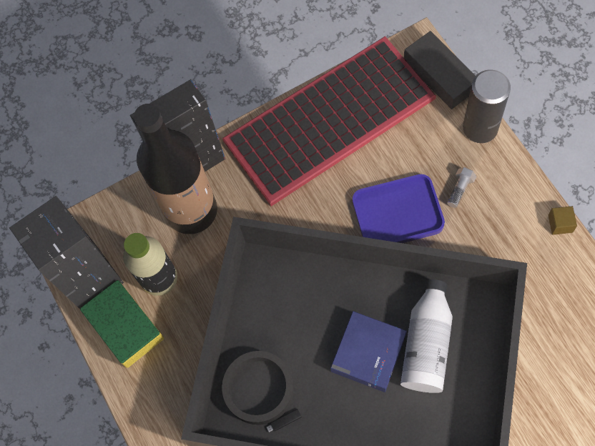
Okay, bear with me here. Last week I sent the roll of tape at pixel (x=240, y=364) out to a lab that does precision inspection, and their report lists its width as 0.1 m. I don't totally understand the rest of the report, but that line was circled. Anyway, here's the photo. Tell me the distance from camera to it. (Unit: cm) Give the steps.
Real size = 10.0 cm (given)
Edge pixels: (226, 403), (290, 371)
Size in the image = √((290 − 226)² + (403 − 371)²) = 72 px
Focal length ≈ 930 px
Distance from the camera = focal length × real size / size in the image = 930 × 10.0 / 72 = 129.2 cm
